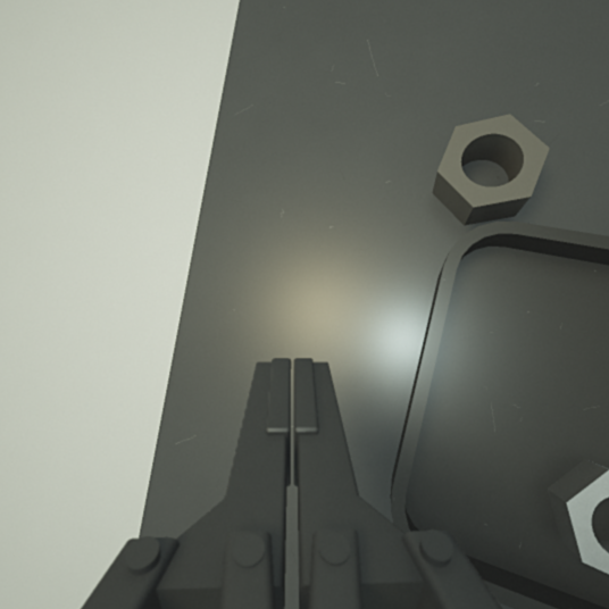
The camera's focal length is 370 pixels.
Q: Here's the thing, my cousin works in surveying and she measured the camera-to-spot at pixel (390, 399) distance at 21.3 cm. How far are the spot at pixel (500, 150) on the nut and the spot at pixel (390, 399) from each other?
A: 15.6 cm.
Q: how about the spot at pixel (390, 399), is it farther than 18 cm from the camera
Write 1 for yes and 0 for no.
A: 1
